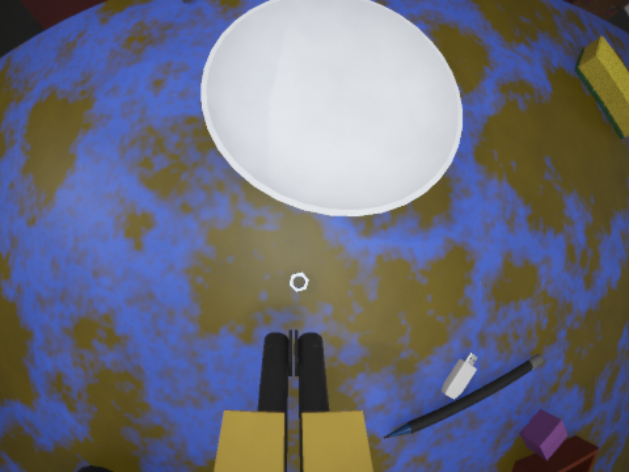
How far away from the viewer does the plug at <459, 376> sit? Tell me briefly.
The plug at <459, 376> sits 6.8 inches from the camera.
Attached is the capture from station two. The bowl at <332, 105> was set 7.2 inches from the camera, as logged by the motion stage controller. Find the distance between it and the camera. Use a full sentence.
The bowl at <332, 105> has a depth from the camera of 7.2 inches.
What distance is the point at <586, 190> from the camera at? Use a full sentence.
The camera is separated from the point at <586, 190> by 8.3 inches.
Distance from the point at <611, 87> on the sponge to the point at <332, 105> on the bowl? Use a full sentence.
A string stretched from the point at <332, 105> on the bowl to the point at <611, 87> on the sponge would measure 12.6 inches.
